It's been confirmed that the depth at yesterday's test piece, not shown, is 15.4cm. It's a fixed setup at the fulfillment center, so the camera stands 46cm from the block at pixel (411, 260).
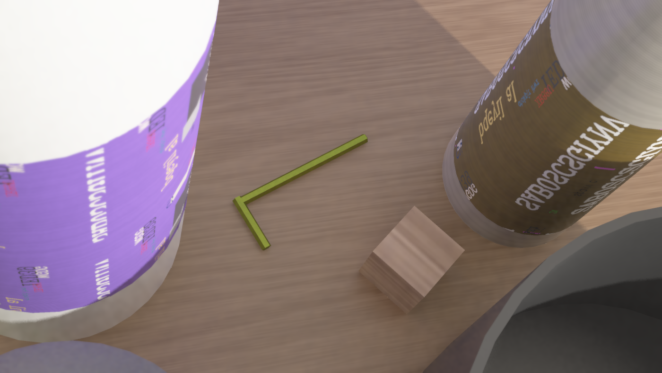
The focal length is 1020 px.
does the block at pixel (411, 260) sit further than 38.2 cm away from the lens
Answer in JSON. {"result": true}
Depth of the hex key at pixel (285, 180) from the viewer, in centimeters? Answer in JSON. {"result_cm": 49.1}
